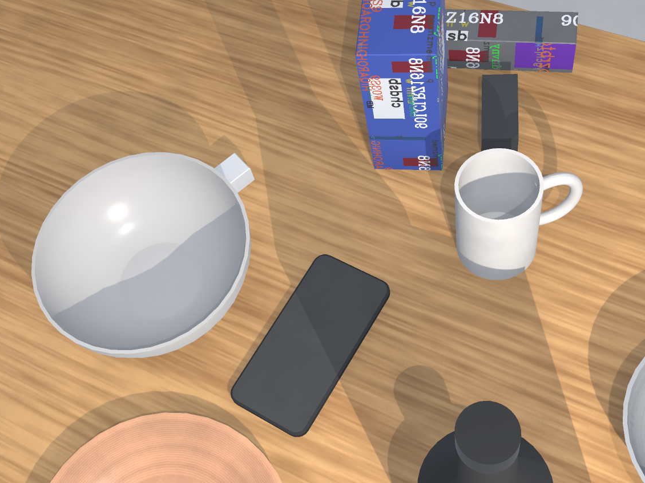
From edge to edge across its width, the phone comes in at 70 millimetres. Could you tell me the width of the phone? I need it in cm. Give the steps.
Real span ≈ 7.0 cm (from the question)
There's nothing to calculate: the width is 7.0 cm.
